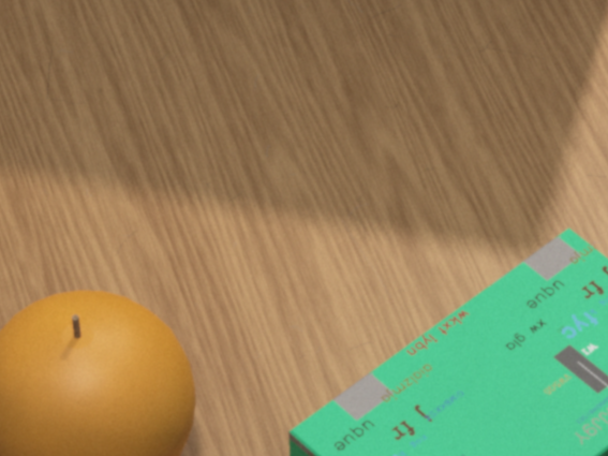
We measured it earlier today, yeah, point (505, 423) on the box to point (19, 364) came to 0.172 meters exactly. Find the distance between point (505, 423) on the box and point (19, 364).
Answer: 0.172 meters.
